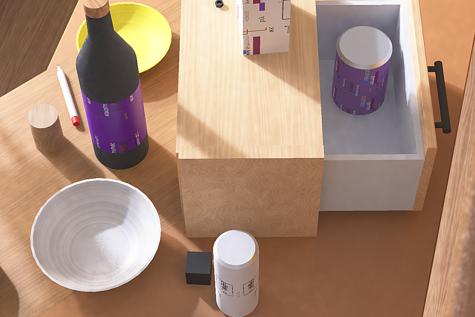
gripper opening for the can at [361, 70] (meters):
0.07
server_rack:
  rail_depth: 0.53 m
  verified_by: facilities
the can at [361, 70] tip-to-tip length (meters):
0.13
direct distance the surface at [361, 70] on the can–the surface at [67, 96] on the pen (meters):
0.42
